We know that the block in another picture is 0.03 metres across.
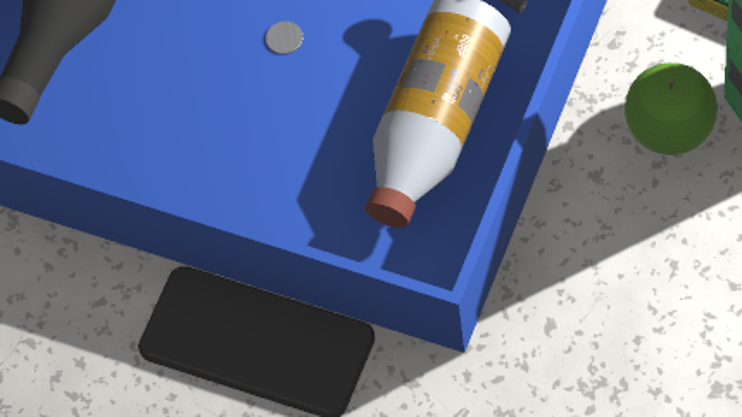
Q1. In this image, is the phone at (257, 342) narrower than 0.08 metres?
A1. Yes

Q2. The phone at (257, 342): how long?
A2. 0.14 metres

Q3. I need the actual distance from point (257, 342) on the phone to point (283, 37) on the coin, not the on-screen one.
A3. 0.23 metres

